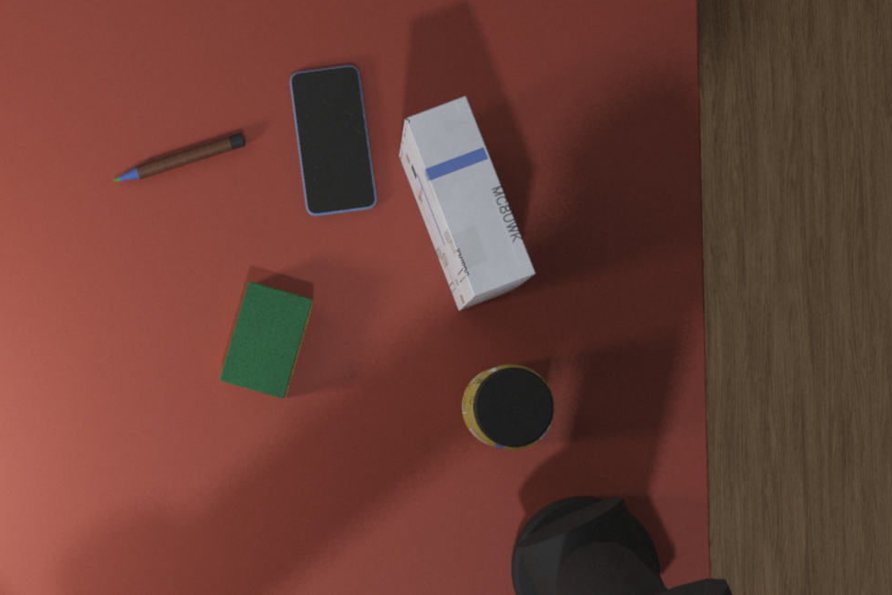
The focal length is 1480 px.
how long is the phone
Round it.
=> 15 centimeters, roughly.
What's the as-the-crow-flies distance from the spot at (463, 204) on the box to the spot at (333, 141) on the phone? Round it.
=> It's about 24 centimeters.
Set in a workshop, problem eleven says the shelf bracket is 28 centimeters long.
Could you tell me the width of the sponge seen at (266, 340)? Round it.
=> Roughly 7 centimeters.
